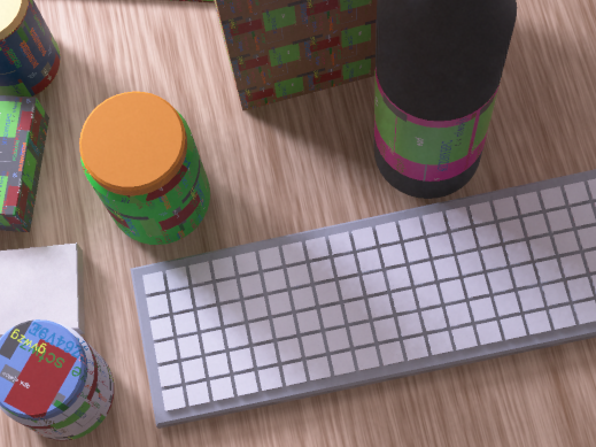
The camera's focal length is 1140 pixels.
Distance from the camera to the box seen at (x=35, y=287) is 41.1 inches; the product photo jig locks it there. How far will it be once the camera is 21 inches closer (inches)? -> 20.1 inches
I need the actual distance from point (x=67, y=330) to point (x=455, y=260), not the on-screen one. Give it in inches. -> 13.8 inches
